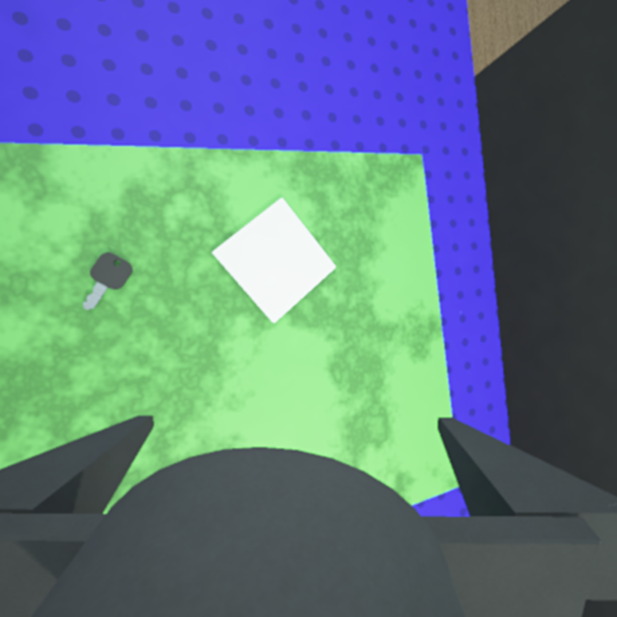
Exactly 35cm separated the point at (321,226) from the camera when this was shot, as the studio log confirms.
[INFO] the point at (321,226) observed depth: 35cm.
